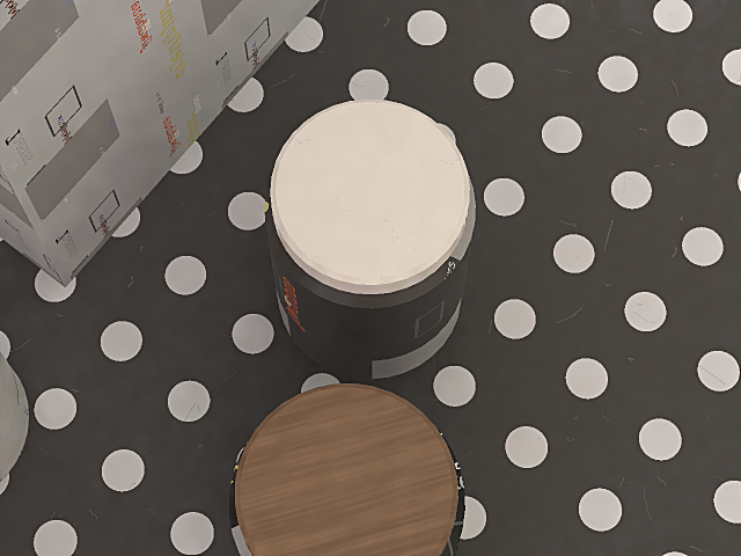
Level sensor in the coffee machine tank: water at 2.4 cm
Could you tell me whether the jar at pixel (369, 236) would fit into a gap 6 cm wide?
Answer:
no
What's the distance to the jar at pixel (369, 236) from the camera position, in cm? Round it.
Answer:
63 cm
